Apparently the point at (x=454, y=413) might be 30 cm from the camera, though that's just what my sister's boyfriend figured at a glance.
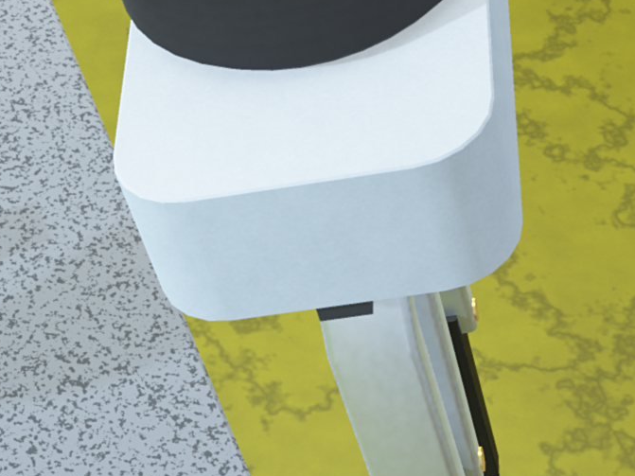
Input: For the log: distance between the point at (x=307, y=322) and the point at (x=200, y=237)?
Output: 158.2 cm
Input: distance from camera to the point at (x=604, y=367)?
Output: 186.6 cm
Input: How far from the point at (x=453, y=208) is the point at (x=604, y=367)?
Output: 158.7 cm
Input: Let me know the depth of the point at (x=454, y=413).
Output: 37.8 cm
